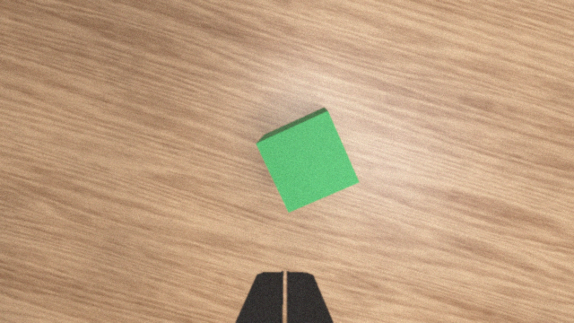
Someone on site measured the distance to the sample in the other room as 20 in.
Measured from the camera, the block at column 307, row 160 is 7.5 in away.
